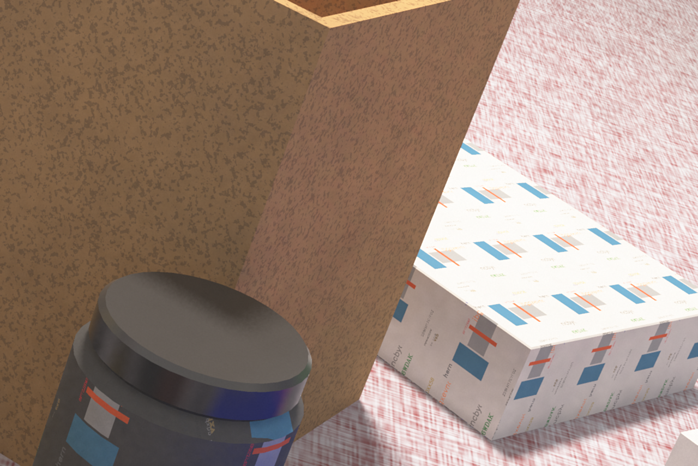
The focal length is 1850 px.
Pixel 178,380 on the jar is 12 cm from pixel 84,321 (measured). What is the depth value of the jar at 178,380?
55.9 cm
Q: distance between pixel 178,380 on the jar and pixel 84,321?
12 cm
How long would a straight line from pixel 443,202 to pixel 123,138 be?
34.5 cm
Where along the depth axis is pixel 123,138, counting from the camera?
64.7 cm
